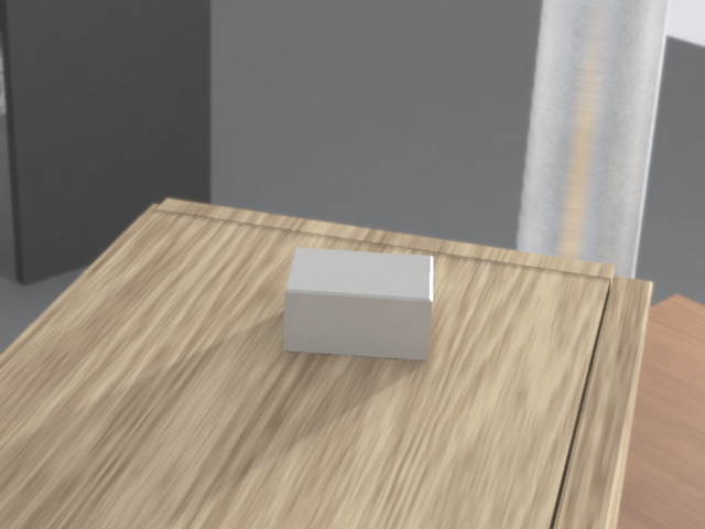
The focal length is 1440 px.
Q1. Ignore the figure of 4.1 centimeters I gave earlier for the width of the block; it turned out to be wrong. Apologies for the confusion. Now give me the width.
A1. around 4.6 centimeters

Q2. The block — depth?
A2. around 44.6 centimeters

